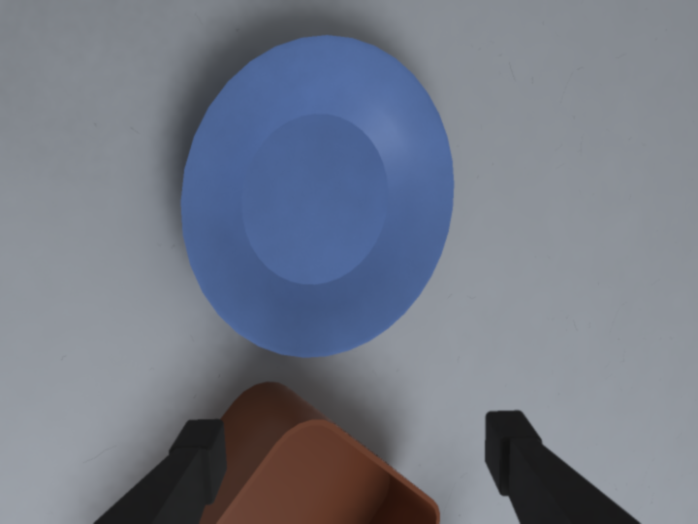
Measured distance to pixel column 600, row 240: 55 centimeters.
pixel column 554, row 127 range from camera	47.5 centimeters.
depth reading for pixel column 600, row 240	55 centimeters.
